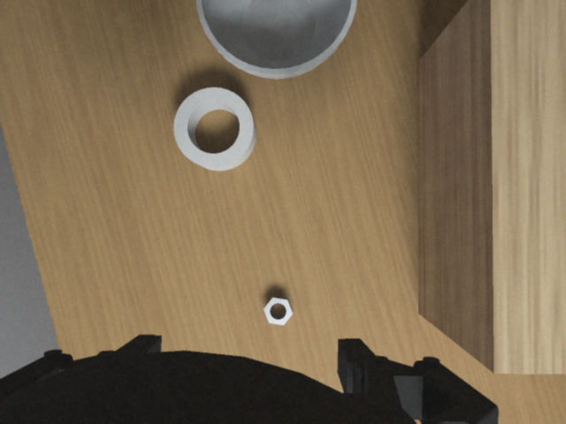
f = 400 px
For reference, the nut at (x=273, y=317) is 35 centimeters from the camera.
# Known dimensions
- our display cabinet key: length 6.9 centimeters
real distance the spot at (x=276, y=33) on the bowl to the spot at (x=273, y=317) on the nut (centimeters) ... 25.4
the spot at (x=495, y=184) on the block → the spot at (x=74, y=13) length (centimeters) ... 38.3
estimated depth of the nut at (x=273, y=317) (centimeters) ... 35
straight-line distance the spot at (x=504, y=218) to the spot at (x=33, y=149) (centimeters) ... 38.9
